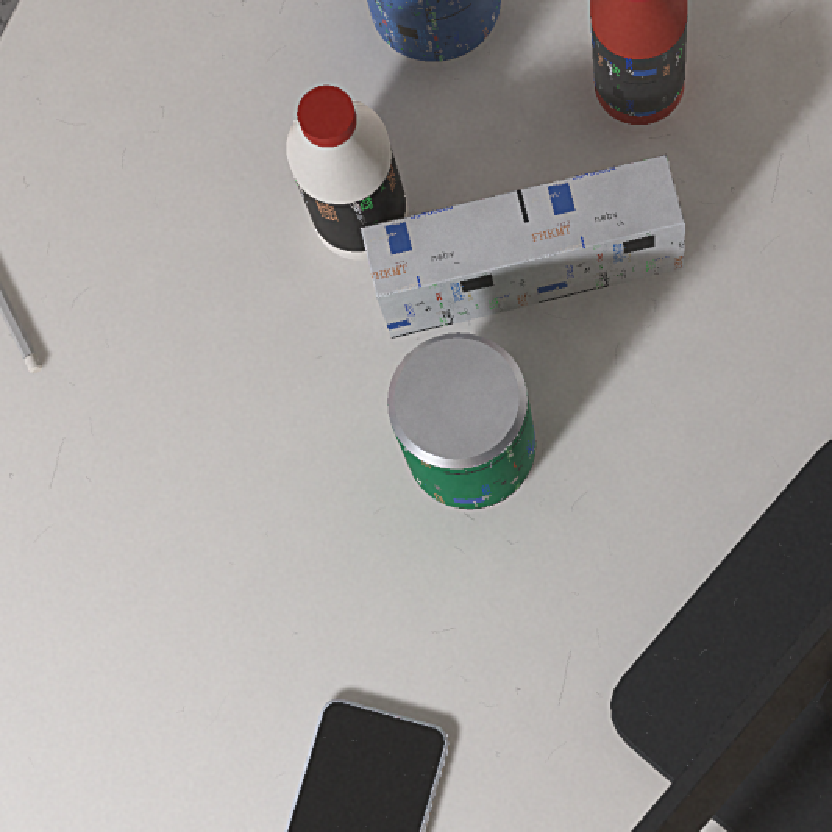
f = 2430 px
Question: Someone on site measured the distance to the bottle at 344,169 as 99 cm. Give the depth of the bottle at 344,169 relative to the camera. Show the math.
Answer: Depth = 99.0 cm (from the question)
So the depth is 99.0 cm.
